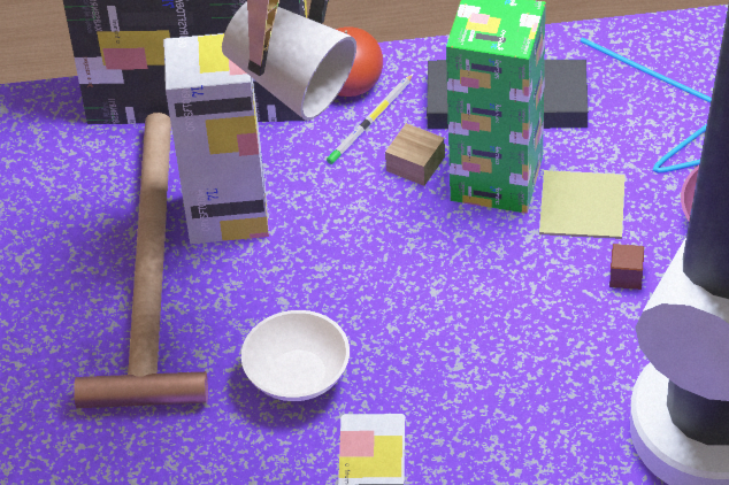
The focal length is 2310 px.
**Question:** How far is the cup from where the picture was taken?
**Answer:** About 1.81 meters.

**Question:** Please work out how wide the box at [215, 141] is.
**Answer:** About 0.07 meters.

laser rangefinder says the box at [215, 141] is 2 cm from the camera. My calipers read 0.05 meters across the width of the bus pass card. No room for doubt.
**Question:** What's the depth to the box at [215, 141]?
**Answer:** That 2 cm doesn't fit this picture. I'd estimate 1.98 meters.

